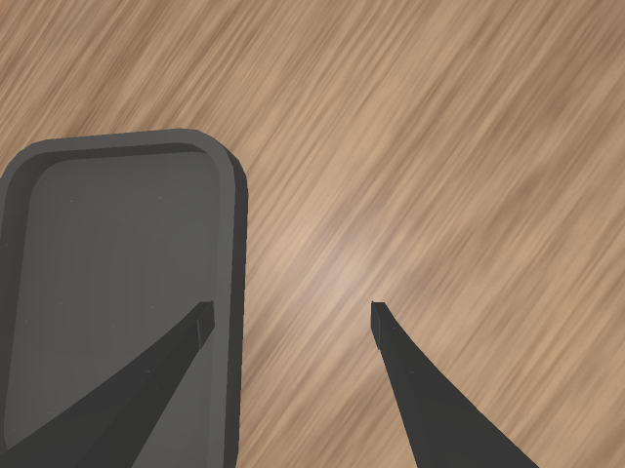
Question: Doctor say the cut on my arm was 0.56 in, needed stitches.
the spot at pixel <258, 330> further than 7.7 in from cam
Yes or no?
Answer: no

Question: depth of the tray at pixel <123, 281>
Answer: Measured from the camera, the tray at pixel <123, 281> is 7.3 in away.

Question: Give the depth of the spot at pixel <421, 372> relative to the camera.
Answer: The camera depth at the spot at pixel <421, 372> is 3.5 in.

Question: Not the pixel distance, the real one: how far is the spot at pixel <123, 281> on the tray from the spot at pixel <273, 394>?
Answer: Taking depth into account, the spot at pixel <123, 281> on the tray and the spot at pixel <273, 394> are 4.1 in apart.

